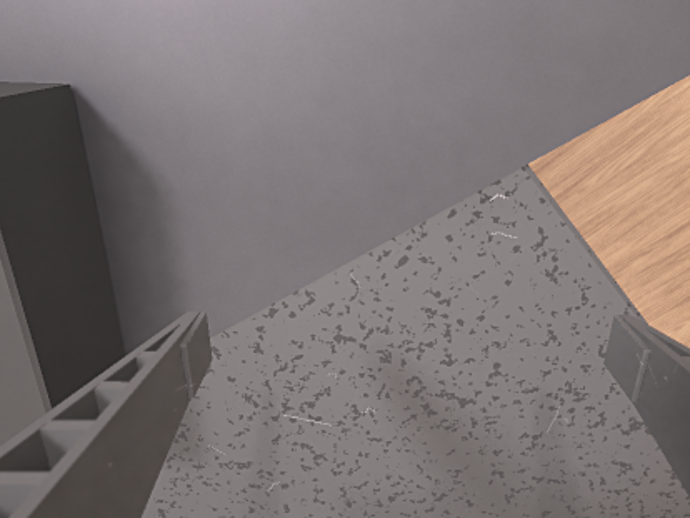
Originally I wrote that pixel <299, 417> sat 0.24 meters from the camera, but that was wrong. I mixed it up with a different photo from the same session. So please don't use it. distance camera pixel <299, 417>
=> 0.218 meters
